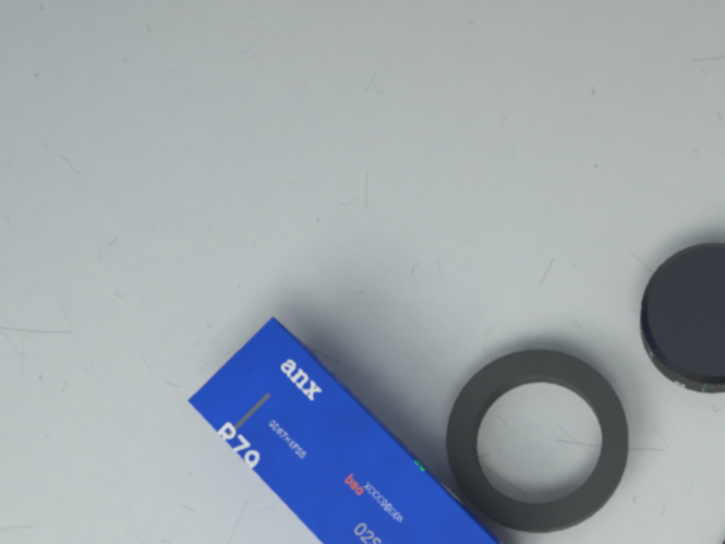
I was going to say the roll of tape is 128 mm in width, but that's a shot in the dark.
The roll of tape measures 106 mm across.
